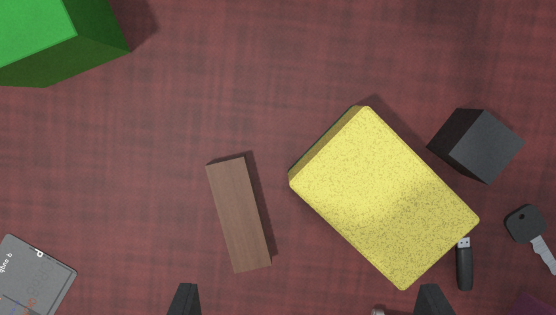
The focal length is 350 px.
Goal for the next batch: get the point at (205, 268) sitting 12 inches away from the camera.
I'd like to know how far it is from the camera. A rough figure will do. The point at (205, 268) sits about 10 inches away.
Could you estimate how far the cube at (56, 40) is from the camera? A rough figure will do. Depth: 6 inches.
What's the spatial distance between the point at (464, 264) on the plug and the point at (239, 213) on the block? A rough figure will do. I'd say 6 inches.
